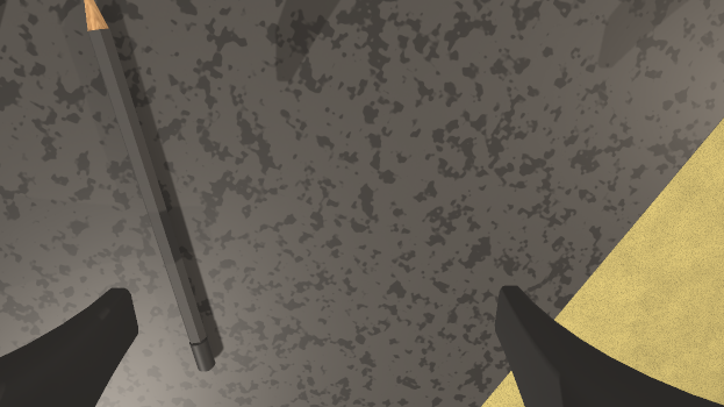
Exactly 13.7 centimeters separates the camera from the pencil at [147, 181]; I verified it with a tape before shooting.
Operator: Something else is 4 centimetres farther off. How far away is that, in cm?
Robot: 17.7 centimetres
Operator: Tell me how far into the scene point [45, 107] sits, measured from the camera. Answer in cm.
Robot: 13.4 centimetres
